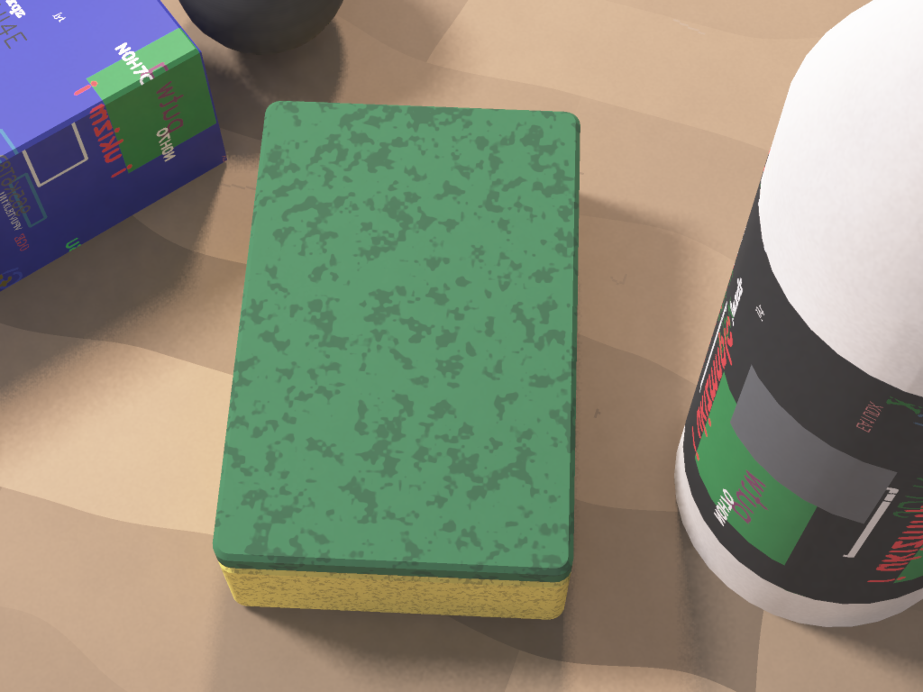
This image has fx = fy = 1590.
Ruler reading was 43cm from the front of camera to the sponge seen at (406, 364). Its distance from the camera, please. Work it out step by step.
Depth ~ 43.0 cm (as stated)
There's nothing to calculate: the depth is 43.0 cm.
